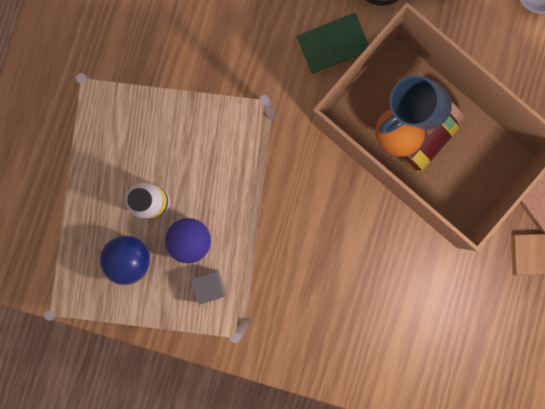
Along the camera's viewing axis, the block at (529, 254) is 1.57 metres out.
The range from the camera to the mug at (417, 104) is 1.46 metres.
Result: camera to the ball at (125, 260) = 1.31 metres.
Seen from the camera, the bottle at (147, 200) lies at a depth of 1.27 metres.
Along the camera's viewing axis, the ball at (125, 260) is 1.31 metres out.
